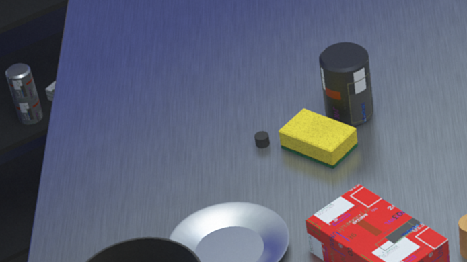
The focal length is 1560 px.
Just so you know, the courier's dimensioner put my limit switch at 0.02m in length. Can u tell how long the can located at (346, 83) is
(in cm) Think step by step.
Distance: about 232.9 cm
Endpoints: (342, 42), (351, 125)
Span in the image = sqrt((351 - 342)^2 + (125 - 42)^2) = 83 px
Physical span = distance * span in the image / focal length = 232.9 * 83 / 1560 = 12.4 cm
